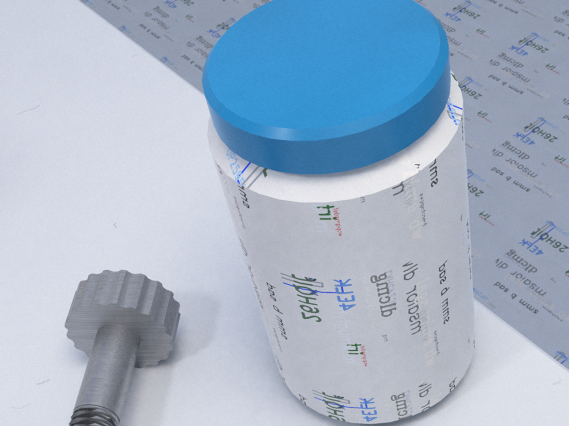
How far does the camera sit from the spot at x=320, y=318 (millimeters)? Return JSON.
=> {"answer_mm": 271}
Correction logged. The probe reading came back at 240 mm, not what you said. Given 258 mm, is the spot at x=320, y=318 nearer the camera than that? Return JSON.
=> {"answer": true}
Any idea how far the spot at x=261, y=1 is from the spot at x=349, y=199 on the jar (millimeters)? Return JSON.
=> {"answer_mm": 1764}
